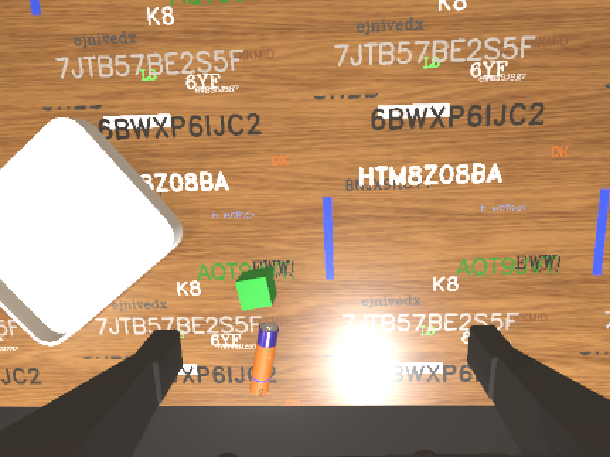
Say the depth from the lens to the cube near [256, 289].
12.8 inches

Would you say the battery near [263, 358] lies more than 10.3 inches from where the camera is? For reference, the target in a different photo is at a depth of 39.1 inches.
yes

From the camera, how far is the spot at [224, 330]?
14.5 inches

